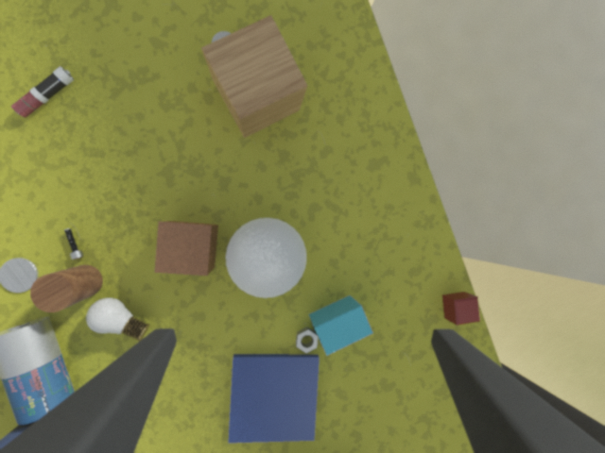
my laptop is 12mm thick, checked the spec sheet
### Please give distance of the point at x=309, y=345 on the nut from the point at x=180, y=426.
120mm

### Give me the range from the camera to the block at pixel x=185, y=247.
214mm

